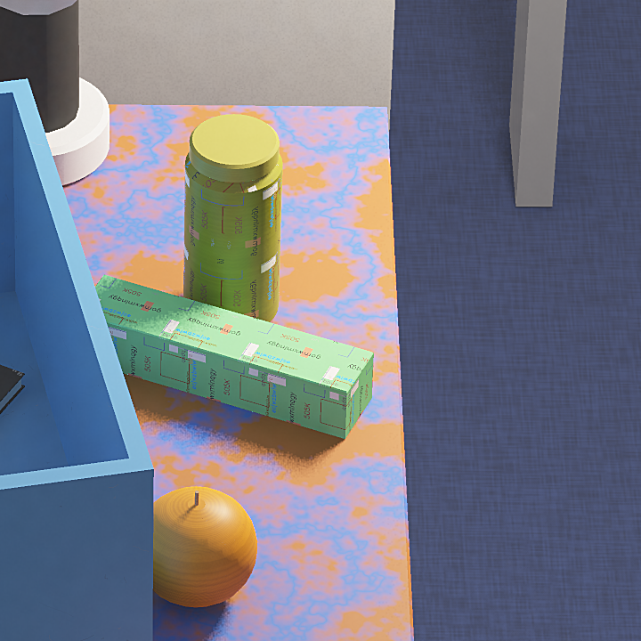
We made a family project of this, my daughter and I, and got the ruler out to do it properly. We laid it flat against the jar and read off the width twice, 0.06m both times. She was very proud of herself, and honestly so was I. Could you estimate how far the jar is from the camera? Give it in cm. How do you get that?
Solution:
Physical span ≈ 6.0 cm (as stated)
Edges: (184, 216), (280, 218)
Apparent span = √((280 − 184)² + (218 − 216)²) = 96 px
Focal length ≈ 4990 px
Depth = focal length × physical span / apparent span = 4990 × 6.0 / 96 = 311.9 cm
